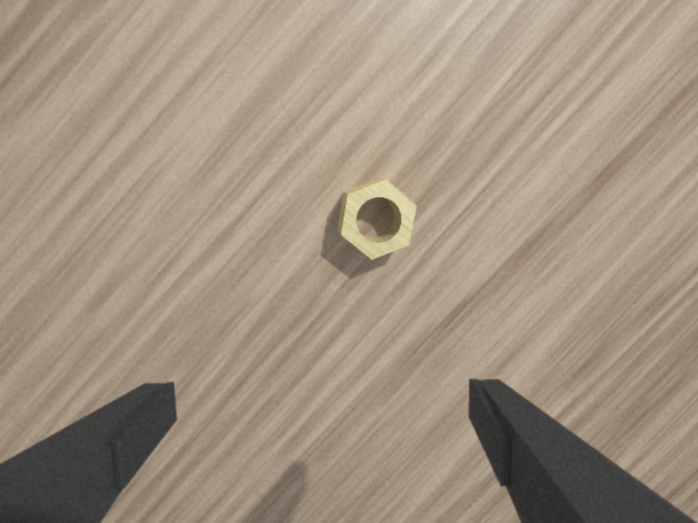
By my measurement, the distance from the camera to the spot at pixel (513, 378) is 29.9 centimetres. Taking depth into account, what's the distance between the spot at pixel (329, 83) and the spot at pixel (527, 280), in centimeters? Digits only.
15.5

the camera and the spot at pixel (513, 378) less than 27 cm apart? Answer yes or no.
No

